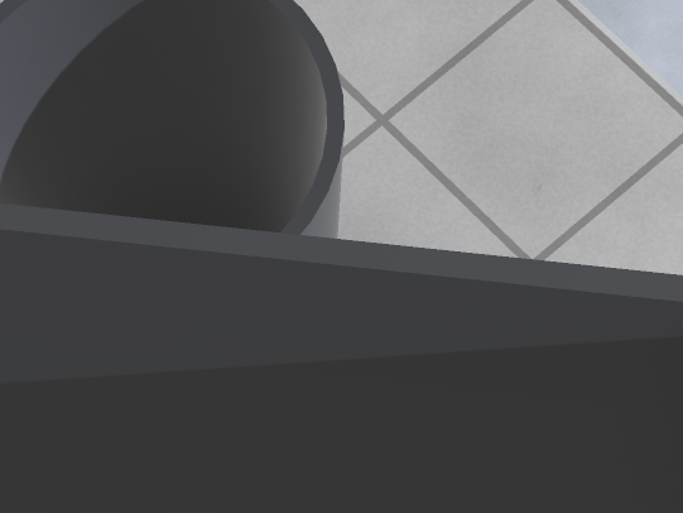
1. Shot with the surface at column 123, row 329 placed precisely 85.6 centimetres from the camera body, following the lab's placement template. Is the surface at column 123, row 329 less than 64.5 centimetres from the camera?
Nope.
